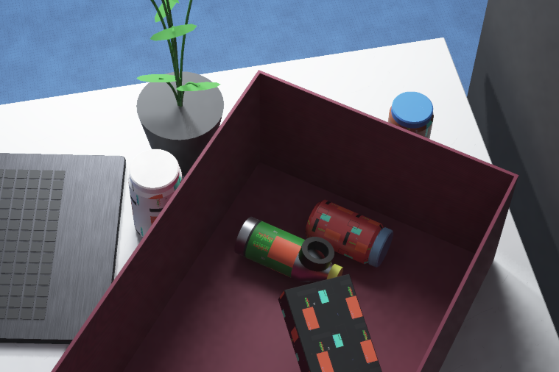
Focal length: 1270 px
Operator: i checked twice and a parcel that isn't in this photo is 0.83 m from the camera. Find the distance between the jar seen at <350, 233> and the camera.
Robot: Maybe 1.86 m.
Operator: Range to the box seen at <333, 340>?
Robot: Maybe 1.7 m.
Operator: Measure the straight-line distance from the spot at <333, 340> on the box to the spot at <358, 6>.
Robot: approx 1.53 m
